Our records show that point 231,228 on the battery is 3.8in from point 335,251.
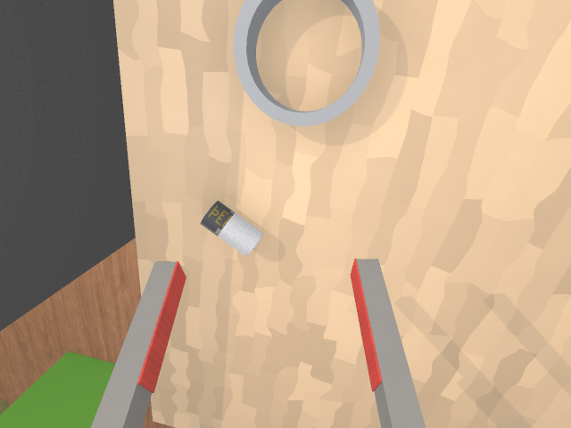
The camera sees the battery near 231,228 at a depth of 9.5in.
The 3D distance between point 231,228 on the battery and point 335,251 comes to 3.8in.
